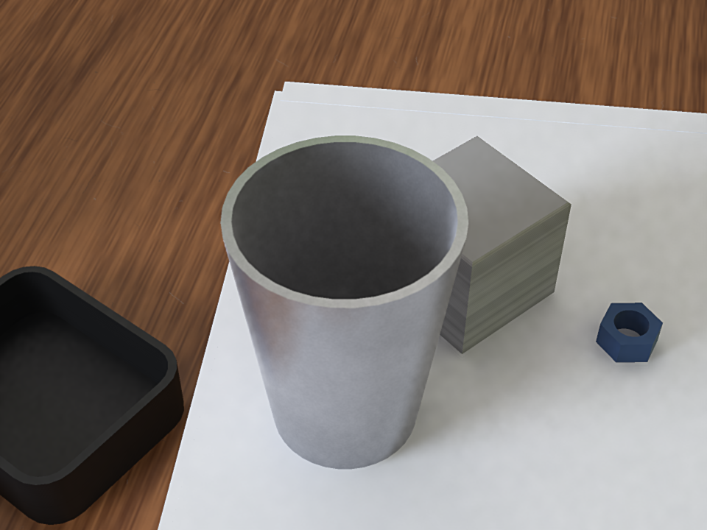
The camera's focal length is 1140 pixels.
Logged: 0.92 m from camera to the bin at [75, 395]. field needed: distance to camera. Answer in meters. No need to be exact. 0.92
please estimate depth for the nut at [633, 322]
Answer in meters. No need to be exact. 0.43
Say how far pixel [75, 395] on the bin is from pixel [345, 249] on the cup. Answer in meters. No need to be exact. 0.59
